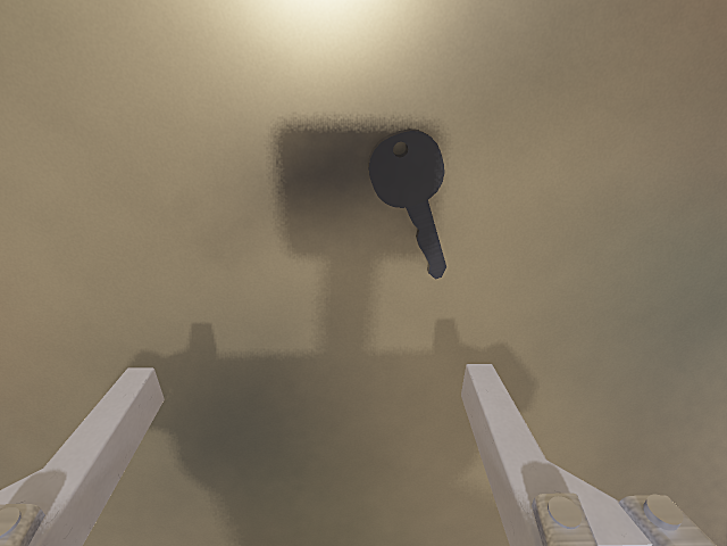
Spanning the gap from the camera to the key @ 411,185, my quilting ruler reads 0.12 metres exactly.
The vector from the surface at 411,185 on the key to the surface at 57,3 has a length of 0.102 metres.
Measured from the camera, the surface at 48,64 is 0.103 metres away.
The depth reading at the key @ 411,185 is 0.12 metres.
